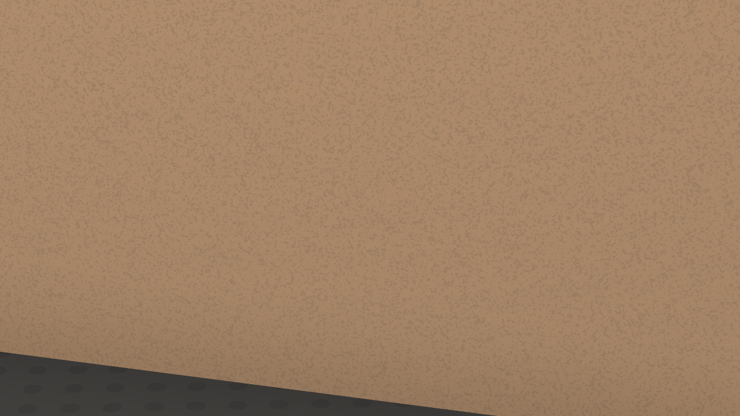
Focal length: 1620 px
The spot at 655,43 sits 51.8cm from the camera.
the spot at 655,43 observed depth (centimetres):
51.8
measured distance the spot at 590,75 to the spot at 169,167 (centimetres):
15.3
